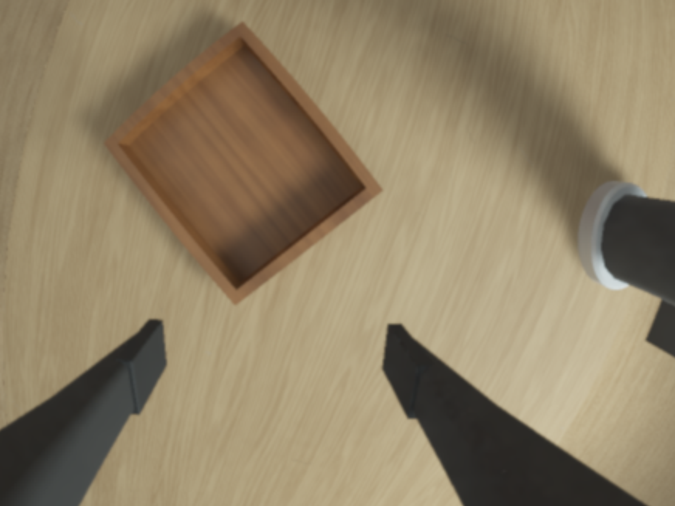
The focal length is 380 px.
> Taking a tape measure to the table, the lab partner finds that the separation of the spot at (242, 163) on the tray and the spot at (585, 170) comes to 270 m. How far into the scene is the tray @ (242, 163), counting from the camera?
232 mm.
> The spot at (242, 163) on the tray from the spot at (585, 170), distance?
I think there's been a mix-up: it looks like 268 mm, not 270 m.
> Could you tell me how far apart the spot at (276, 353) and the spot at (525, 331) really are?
201 mm.
